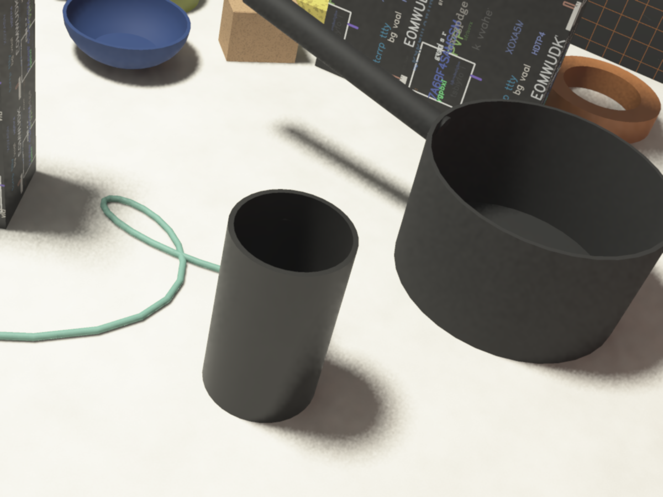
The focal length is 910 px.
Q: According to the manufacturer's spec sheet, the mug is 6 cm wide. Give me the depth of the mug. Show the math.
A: Real size ≈ 6.0 cm, as given
Endpoints: (216, 288), (334, 324)
Apparent size = √((334 - 216)² + (324 - 288)²) = 123 px
Distance from the camera = focal length · real size / apparent size = 910 · 6.0 / 123 = 44.4 cm
